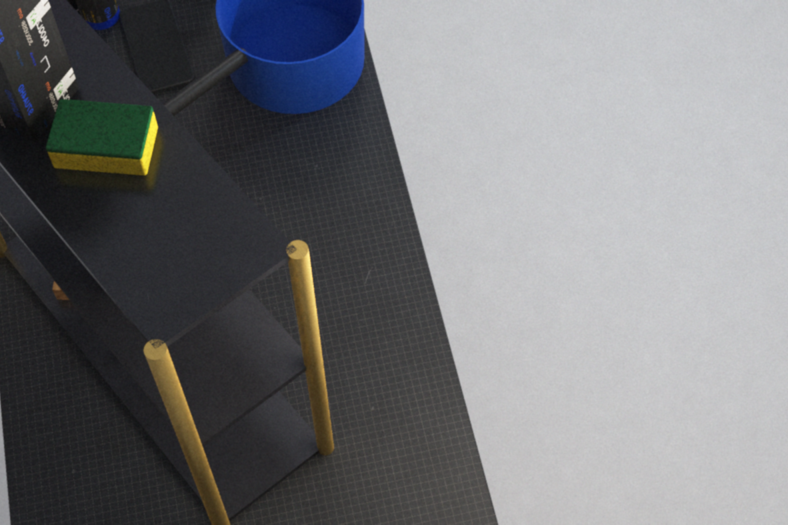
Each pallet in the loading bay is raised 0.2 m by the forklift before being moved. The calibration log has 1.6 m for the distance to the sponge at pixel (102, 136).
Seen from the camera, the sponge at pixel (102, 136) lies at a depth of 1.6 m.
